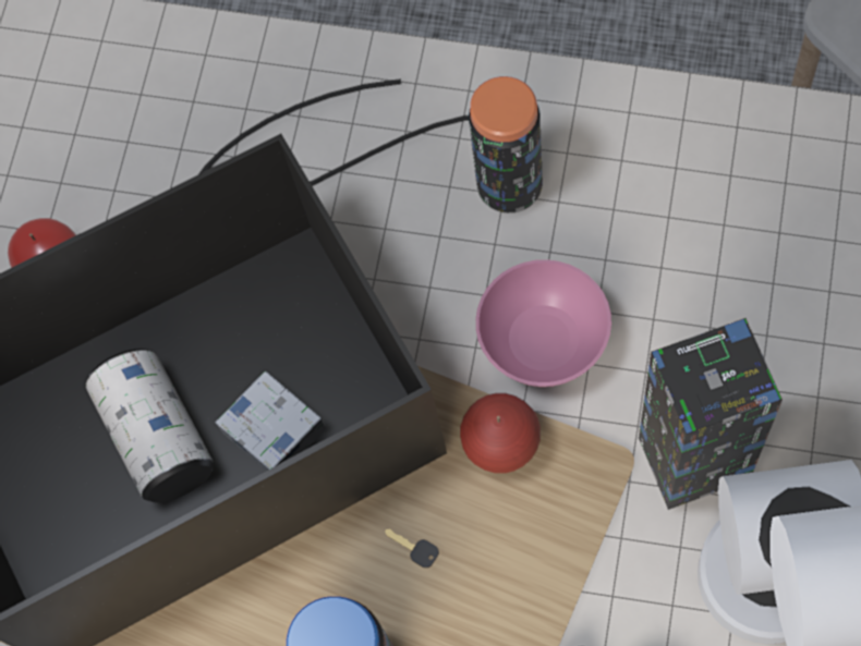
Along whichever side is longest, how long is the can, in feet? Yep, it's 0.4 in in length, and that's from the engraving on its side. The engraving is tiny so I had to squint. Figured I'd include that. It looks closer to 0.4 feet, so I'd double-check that 0.4 in.
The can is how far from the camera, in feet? Roughly 4.2 feet.
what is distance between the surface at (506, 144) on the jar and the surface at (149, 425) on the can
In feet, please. It comes to 1.3 feet.
